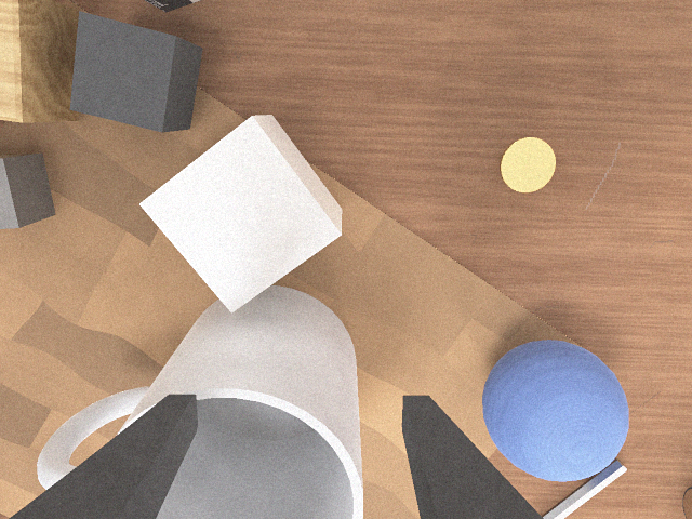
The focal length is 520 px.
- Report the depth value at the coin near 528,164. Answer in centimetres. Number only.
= 21.8
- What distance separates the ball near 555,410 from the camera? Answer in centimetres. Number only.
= 19.2
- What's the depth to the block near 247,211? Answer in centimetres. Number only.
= 17.4
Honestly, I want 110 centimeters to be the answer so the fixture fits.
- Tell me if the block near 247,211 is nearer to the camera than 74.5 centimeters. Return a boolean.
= True
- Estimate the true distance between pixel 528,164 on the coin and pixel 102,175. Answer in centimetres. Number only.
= 17.9
